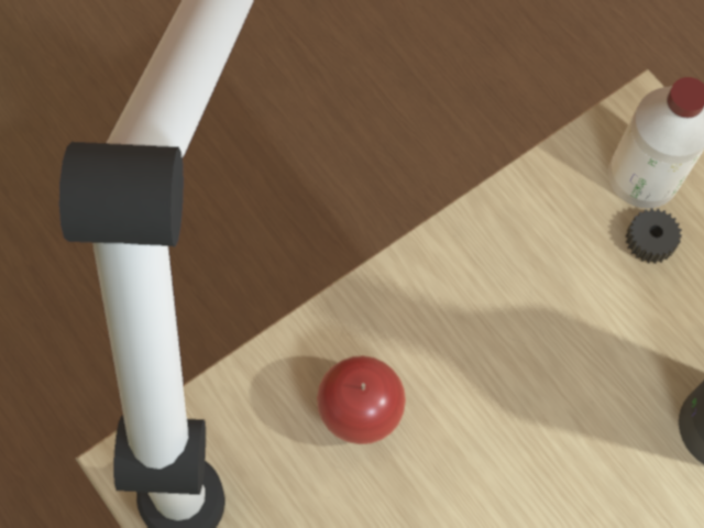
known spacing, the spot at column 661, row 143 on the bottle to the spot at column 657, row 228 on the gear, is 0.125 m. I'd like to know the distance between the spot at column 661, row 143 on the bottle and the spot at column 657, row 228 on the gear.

0.125 m

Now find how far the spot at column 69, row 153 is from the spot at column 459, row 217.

0.659 m

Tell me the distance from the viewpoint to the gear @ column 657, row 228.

1.374 m

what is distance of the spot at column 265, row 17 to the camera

2.661 m

